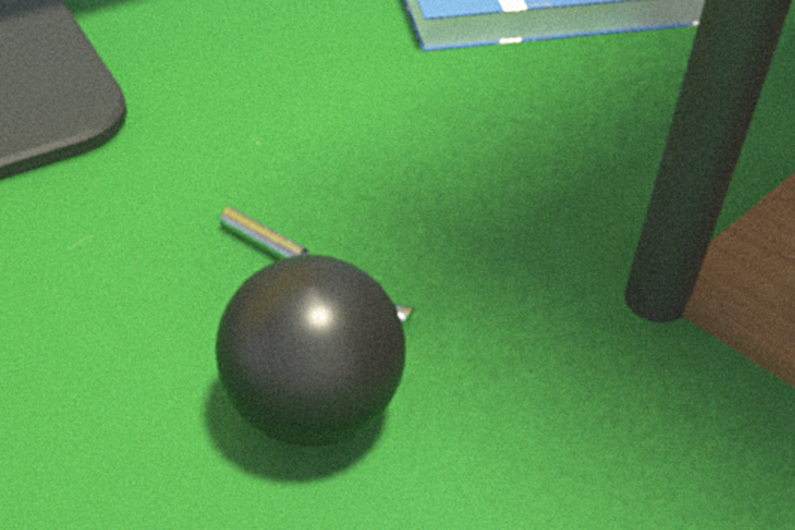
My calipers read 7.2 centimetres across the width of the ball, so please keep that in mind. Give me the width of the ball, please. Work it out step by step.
Physical size ≈ 7.2 cm (your figure)
So the width is 7.2 cm.
